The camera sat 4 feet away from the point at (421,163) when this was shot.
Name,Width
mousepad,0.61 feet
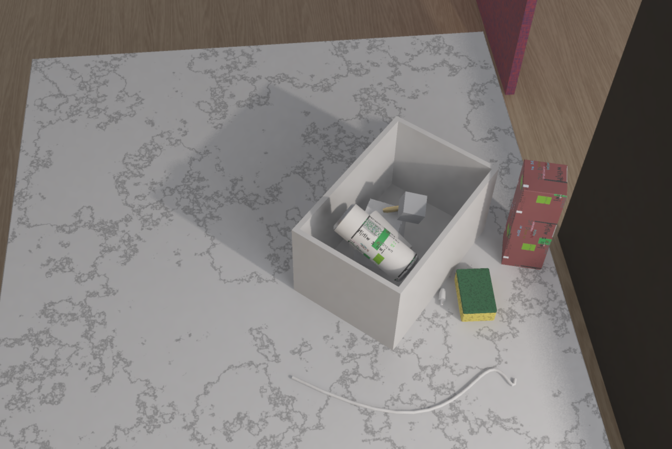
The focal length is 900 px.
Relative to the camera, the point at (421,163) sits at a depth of 4 feet.
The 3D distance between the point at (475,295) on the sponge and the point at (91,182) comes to 2 feet.
